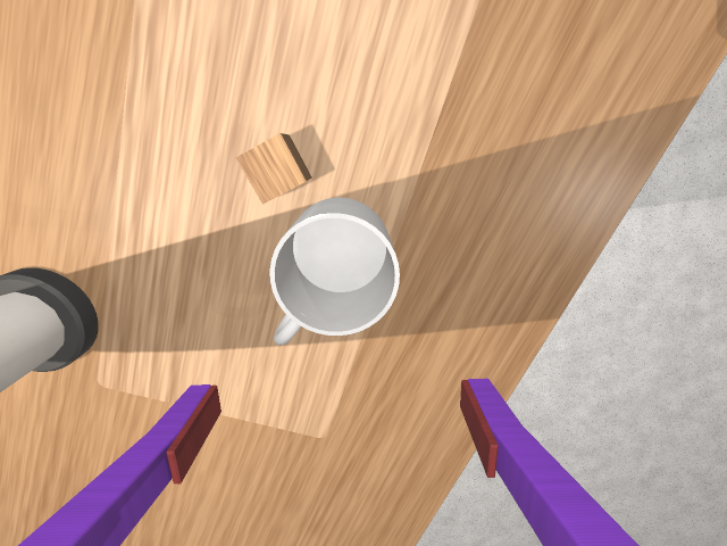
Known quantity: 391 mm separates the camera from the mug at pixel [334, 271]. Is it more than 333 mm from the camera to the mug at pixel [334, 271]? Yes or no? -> Yes
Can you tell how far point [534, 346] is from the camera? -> Roughly 432 mm
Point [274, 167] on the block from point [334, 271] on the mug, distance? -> Roughly 124 mm
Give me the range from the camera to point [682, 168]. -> Roughly 1141 mm
